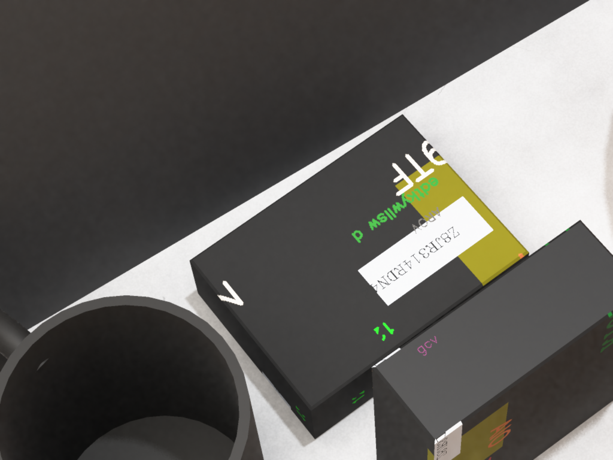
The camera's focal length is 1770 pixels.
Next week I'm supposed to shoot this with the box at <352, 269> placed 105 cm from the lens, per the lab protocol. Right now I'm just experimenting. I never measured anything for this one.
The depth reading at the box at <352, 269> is 56.5 cm.
